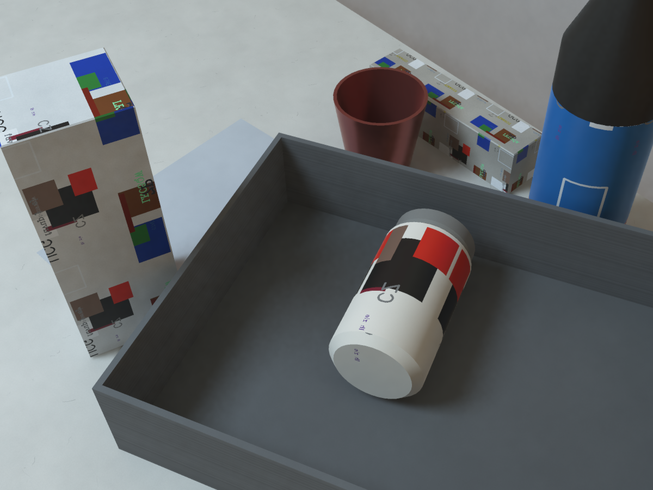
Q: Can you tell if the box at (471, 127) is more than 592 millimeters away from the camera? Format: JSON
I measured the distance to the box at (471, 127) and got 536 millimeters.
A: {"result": false}
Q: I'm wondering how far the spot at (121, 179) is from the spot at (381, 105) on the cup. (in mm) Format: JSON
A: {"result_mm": 227}
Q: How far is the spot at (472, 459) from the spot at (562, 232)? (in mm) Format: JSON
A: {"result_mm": 139}
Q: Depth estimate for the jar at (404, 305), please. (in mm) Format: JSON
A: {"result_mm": 415}
